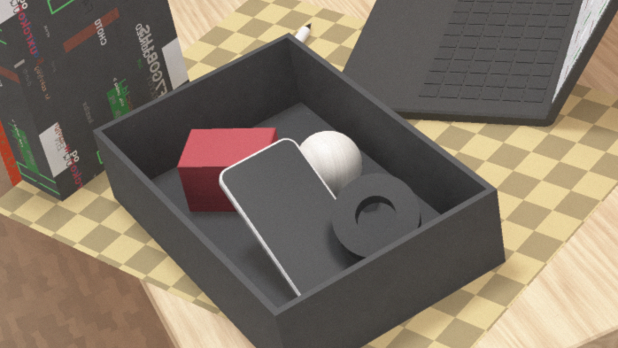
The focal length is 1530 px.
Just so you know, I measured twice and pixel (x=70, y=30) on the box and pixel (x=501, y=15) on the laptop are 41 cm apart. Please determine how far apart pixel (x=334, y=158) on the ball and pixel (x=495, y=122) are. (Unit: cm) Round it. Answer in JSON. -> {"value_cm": 17}
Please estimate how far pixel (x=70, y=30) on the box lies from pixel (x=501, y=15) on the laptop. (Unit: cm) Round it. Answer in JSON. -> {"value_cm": 41}
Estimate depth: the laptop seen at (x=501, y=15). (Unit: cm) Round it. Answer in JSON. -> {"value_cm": 144}
